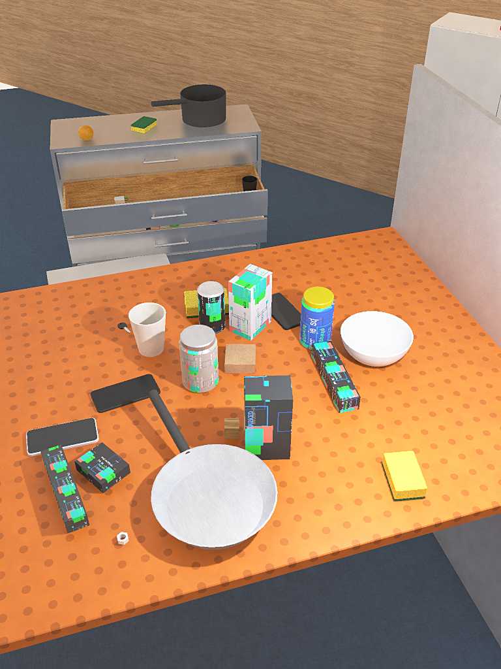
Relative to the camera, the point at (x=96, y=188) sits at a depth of 3.12 metres.
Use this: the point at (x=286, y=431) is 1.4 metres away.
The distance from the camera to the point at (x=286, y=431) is 1.4 metres.
